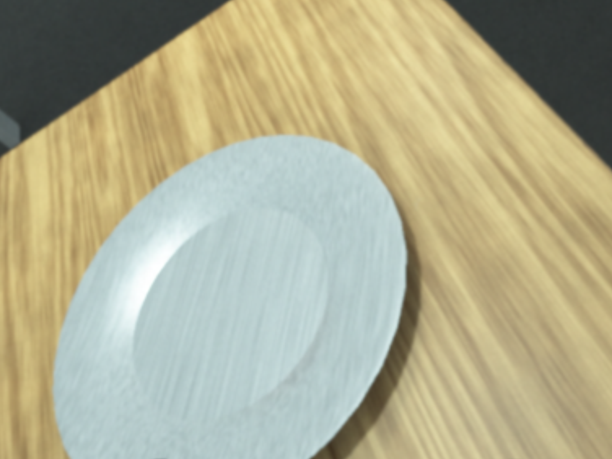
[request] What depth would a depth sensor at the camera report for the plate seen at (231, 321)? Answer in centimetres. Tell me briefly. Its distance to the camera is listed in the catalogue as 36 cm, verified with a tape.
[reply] It's 36 cm, as stated.
